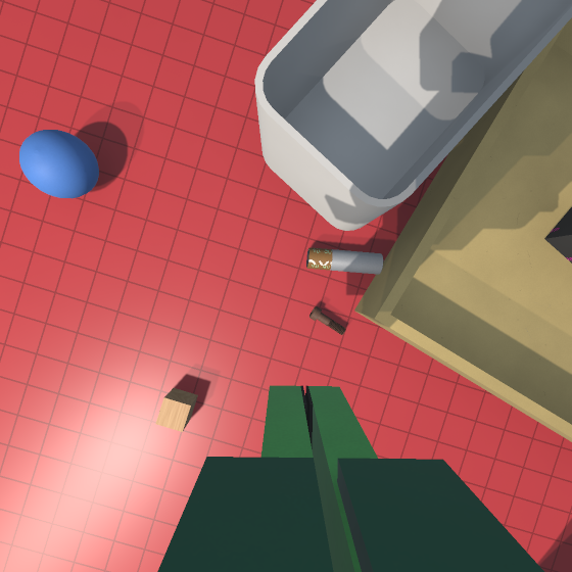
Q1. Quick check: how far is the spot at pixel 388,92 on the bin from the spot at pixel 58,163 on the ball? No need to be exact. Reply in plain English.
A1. Between the spot at pixel 388,92 on the bin and the spot at pixel 58,163 on the ball, the distance is 21 cm.

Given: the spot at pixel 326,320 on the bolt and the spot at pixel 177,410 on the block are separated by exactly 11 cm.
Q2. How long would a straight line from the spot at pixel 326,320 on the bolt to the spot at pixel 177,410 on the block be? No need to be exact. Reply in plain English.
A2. The direct distance between the spot at pixel 326,320 on the bolt and the spot at pixel 177,410 on the block works out to 11 cm.

